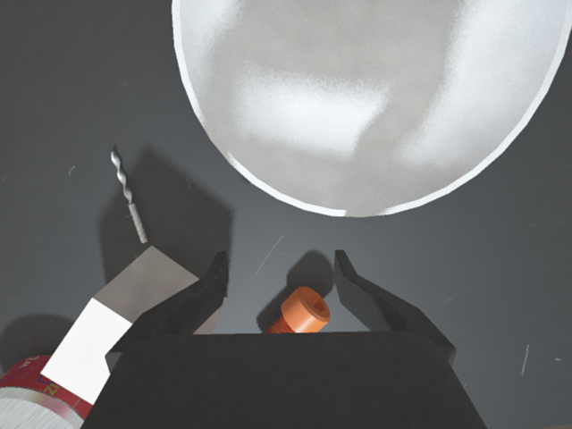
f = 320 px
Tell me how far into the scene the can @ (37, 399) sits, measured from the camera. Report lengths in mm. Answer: 193mm
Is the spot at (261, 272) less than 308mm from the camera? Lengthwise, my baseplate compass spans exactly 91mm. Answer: yep
